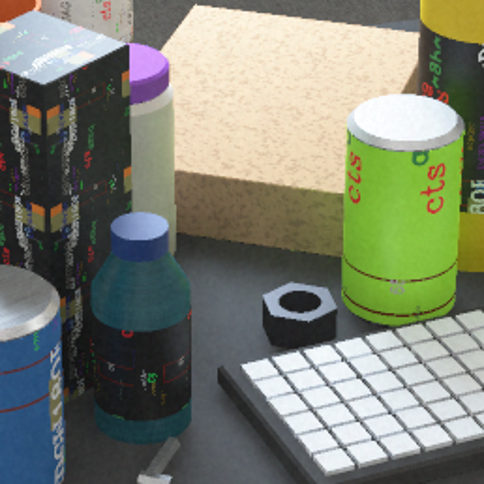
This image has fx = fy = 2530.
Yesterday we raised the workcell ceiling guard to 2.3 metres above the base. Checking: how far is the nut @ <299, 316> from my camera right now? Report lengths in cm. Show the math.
Actual size ≈ 4.2 cm
Endpoints: (263, 316), (336, 316)
Size in pixels = 336 - 263 = 73 px
Depth = focal length × actual size / size in pixels = 2530 × 4.2 / 73 = 145.6 cm
